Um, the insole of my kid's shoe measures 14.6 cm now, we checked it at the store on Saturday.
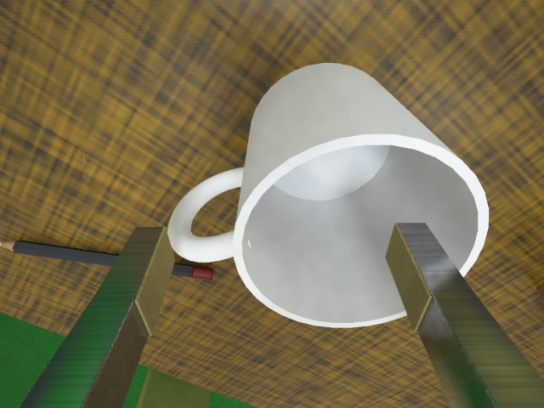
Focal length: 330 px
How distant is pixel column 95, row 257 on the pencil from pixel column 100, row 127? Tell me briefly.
I get 9.5 cm.
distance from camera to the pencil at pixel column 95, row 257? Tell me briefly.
22.5 cm, roughly.
